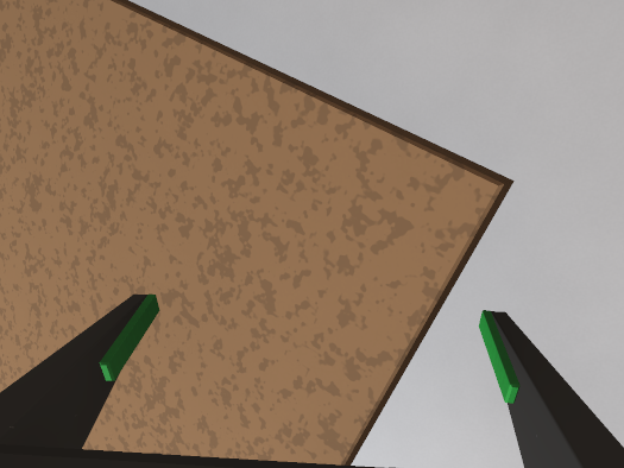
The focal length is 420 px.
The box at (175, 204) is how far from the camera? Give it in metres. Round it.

0.13

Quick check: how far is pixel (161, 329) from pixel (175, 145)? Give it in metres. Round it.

0.06

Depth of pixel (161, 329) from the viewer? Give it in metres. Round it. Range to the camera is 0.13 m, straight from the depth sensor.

0.13

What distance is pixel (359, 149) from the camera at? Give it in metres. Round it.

0.09

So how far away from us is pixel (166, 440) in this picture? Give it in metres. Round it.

0.14

